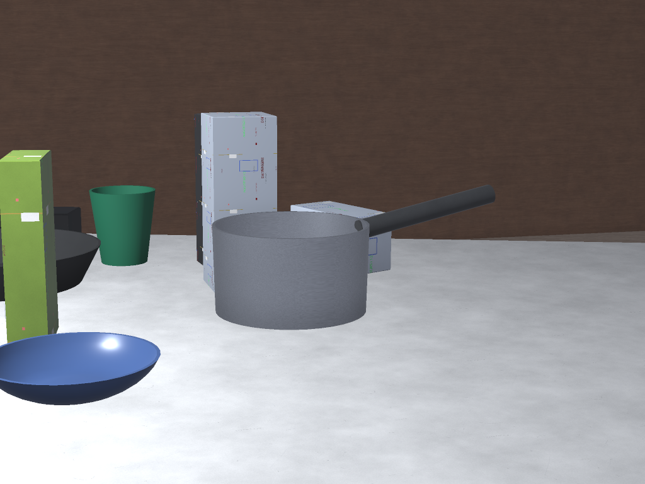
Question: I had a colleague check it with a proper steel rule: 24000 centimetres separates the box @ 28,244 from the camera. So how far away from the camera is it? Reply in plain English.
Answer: That 24000 centimetres doesn't fit this picture. I'd estimate 96.9 centimetres.

